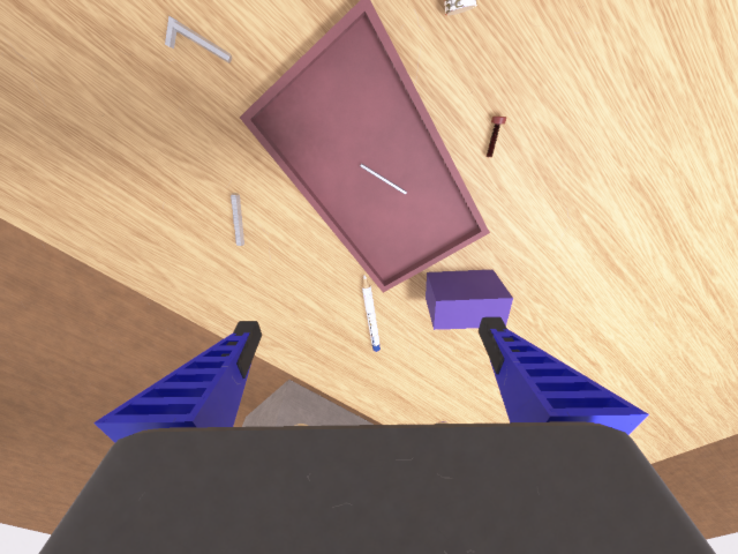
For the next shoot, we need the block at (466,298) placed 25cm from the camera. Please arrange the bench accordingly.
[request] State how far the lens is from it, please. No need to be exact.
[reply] 28cm
